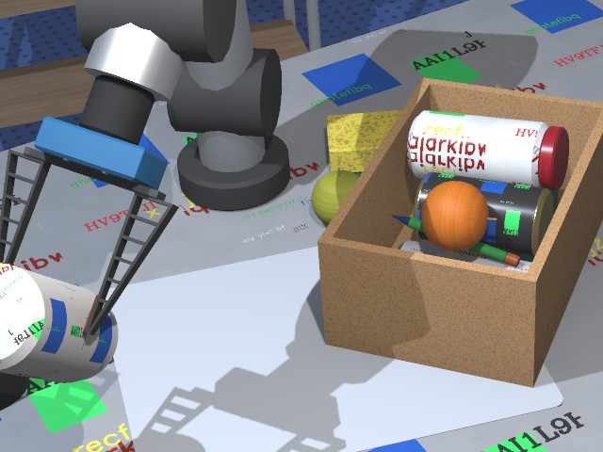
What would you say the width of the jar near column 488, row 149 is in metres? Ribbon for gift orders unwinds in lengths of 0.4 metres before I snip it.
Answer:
Probably around 0.06 metres.
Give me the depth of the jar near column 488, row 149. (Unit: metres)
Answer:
1.46 metres, roughly.
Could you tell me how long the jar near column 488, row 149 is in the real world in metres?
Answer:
Probably 0.15 metres.
